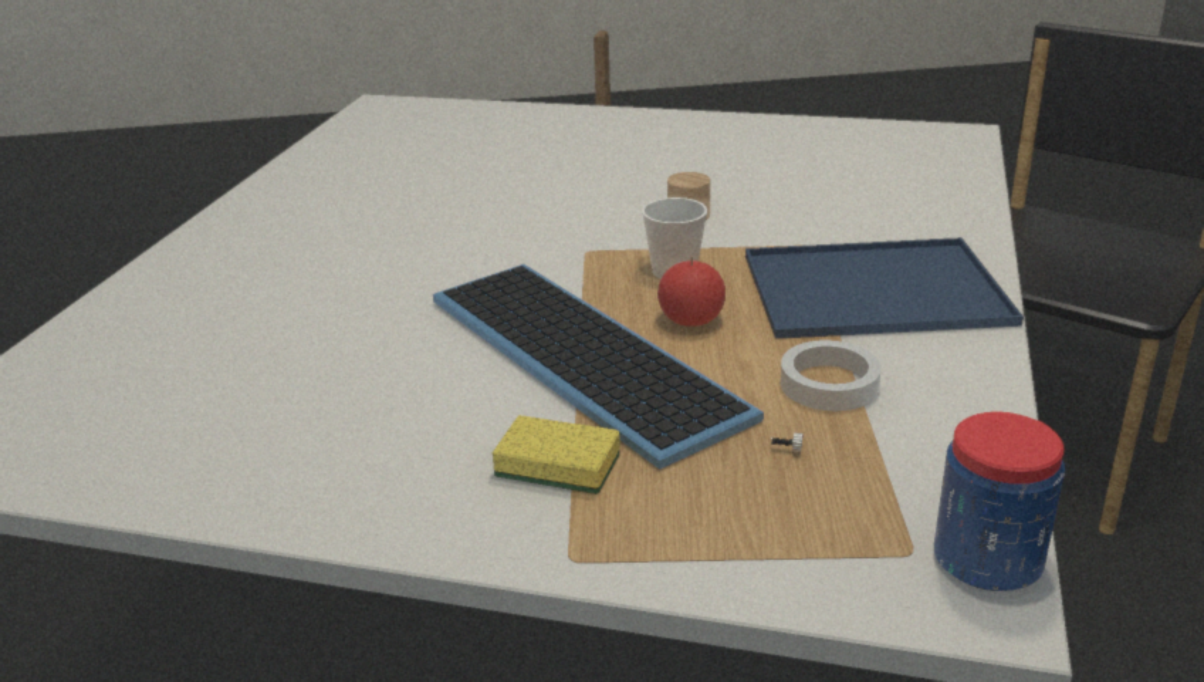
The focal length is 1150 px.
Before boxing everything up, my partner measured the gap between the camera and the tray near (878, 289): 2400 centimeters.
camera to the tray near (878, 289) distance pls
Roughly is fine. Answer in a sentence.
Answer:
2400 centimeters can't be right. It looks like about 136 centimeters.
